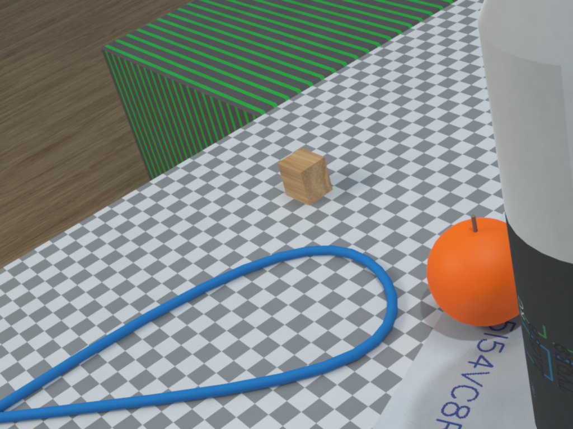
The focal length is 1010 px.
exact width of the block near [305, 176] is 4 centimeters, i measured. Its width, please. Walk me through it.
Real size = 4.0 cm (given)
There's nothing to calculate: the width is 4.0 cm.
